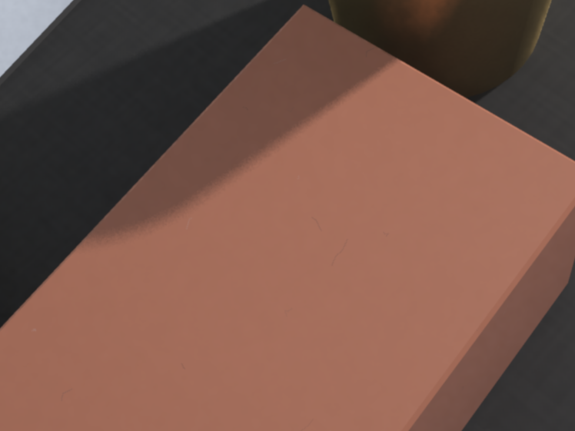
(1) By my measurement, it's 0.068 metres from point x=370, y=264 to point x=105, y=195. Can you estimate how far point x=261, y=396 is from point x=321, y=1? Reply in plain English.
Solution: I get 0.099 metres.
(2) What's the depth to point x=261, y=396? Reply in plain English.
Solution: The camera is 0.153 metres from point x=261, y=396.
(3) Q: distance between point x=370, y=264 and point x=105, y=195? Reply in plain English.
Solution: 0.068 metres
